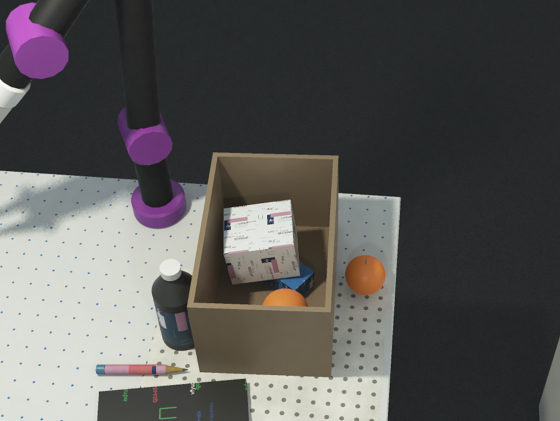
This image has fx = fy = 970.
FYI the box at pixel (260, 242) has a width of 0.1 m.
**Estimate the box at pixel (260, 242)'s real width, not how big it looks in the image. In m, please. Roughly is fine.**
0.1 m

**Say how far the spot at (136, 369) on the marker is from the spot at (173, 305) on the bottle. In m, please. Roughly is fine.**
~0.1 m

